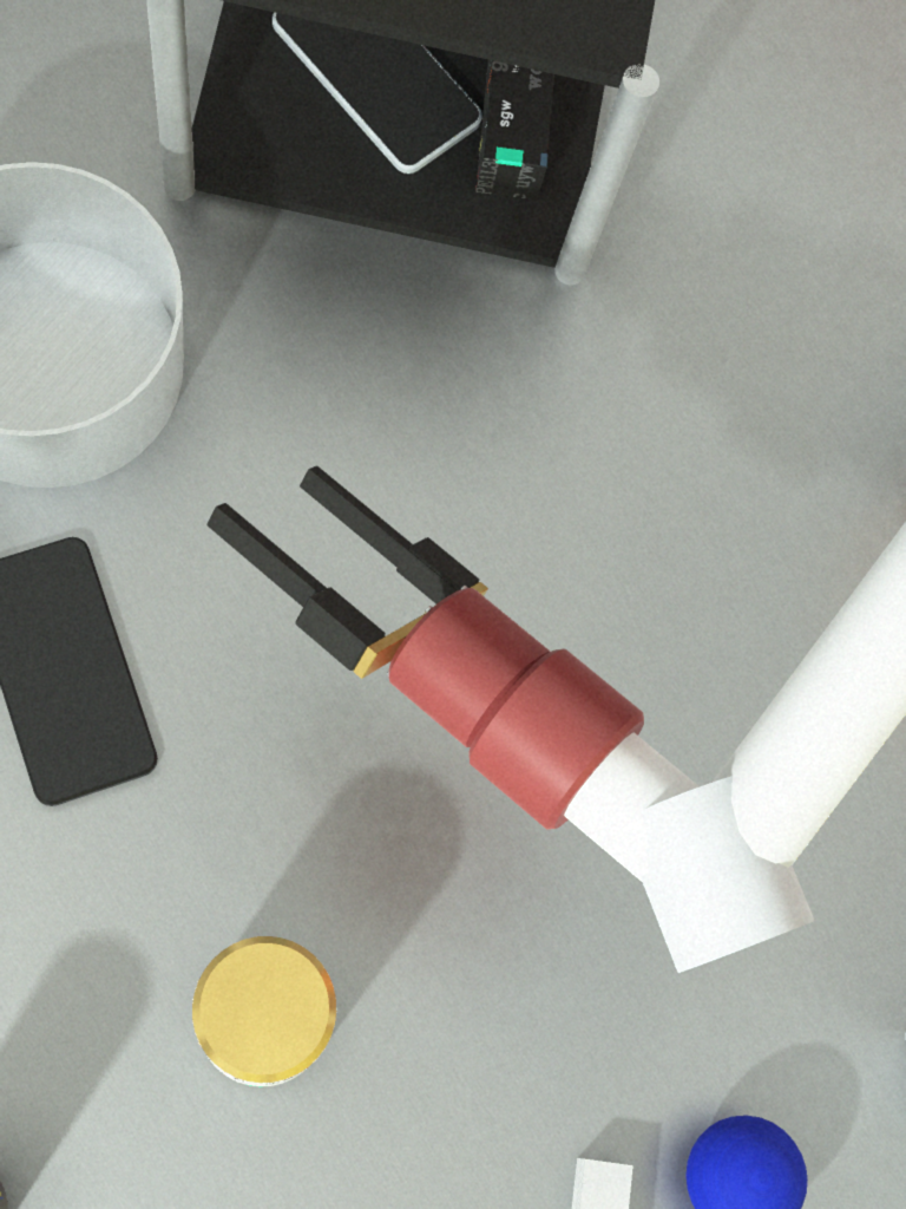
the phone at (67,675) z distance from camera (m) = 1.079
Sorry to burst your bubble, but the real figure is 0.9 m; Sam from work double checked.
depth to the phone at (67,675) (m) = 0.9
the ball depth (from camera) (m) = 0.825
